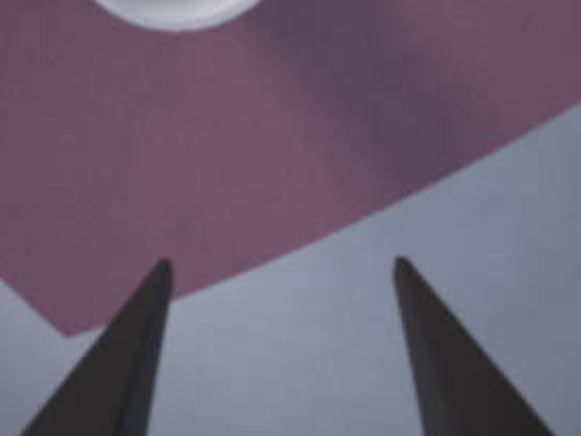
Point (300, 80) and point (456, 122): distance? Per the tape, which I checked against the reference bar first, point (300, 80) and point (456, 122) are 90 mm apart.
90 mm.
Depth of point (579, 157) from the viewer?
Approximately 1200 mm.
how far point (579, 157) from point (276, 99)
Approximately 1249 mm.
